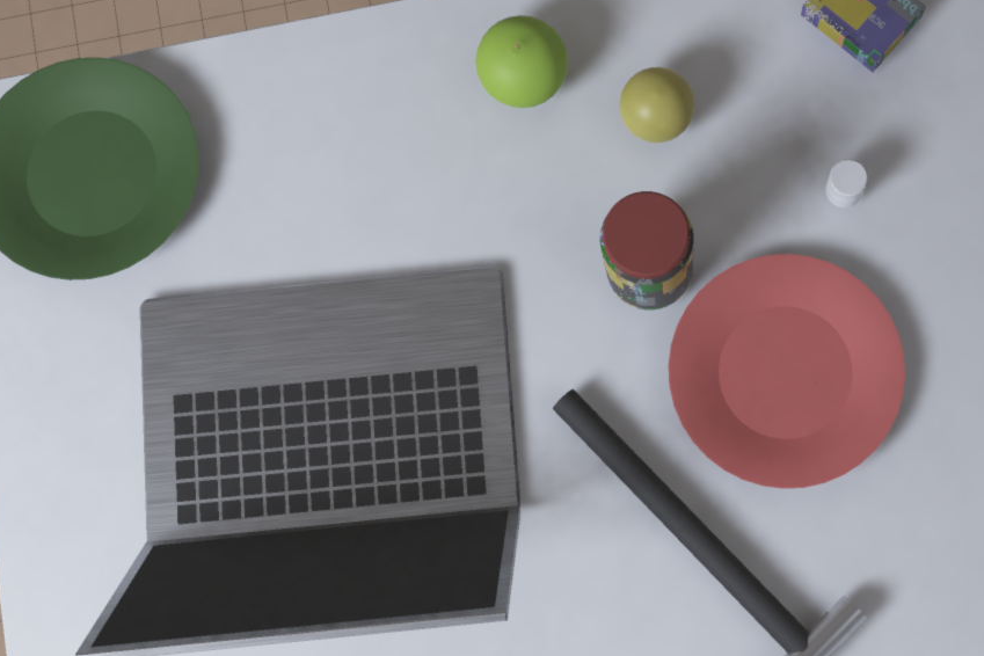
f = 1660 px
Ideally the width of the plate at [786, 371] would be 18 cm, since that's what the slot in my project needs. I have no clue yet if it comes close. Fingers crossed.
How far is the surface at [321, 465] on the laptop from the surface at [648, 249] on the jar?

35 cm

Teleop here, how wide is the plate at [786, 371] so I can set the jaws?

20 cm

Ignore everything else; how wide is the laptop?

32 cm

